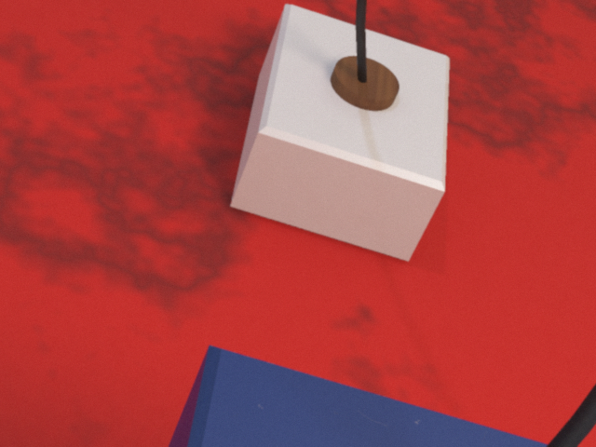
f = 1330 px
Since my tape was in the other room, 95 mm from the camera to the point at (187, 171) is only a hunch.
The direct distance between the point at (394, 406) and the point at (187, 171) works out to 248 mm.
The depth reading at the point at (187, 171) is 466 mm.
